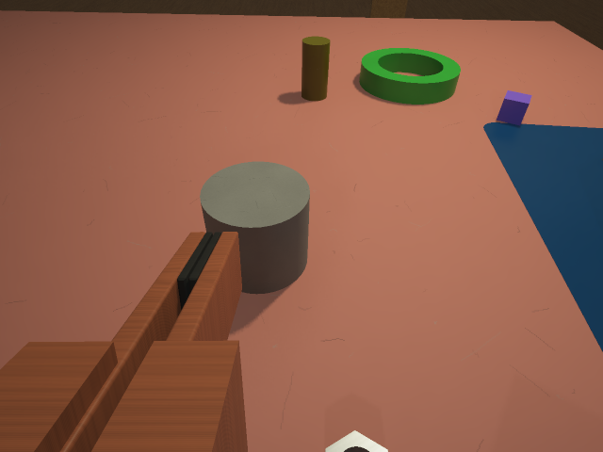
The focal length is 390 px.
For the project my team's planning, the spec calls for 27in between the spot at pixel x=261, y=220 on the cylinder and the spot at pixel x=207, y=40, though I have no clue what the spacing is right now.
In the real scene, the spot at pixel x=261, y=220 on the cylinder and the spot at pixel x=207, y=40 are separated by 19in, point to point.
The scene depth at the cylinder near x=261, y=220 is 8in.
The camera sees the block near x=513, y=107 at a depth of 16in.
